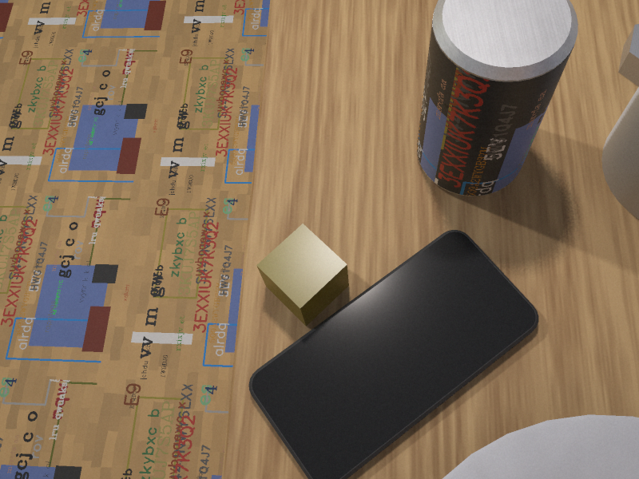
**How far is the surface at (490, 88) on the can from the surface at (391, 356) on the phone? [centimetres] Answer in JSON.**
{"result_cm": 15}

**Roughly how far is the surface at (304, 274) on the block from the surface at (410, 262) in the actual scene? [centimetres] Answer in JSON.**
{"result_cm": 7}

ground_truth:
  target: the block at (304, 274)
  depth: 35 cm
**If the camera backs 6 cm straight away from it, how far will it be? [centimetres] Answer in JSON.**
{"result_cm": 41}

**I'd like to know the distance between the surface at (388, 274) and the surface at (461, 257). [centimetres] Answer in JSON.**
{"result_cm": 4}

